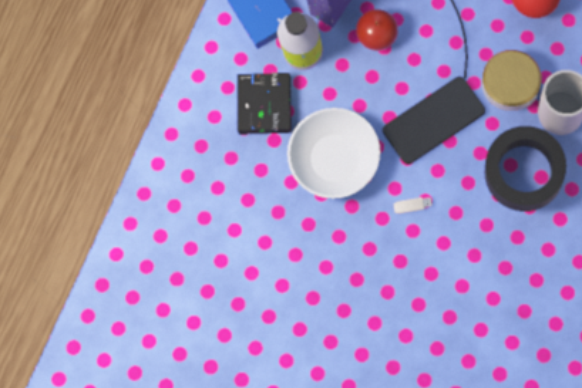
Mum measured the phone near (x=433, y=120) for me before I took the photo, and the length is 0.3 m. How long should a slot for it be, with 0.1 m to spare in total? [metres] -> 0.4 m
